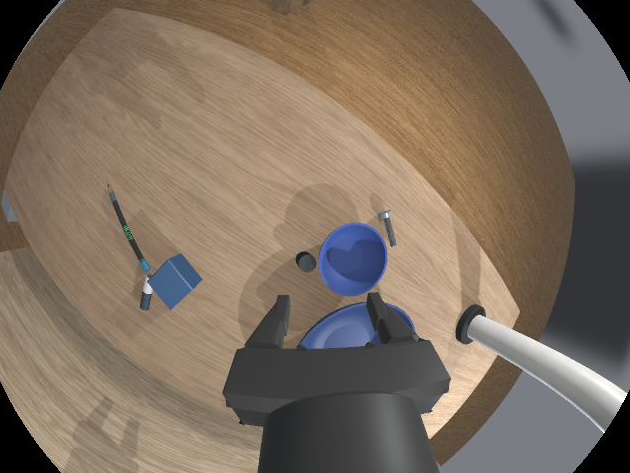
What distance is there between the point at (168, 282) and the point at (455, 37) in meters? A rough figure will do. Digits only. 2.58
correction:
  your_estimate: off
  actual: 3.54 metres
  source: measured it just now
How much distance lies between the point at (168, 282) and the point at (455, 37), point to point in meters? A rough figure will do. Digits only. 3.54
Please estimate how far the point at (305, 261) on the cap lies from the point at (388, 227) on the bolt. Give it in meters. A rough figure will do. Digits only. 0.17
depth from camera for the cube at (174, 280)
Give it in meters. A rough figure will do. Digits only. 0.27
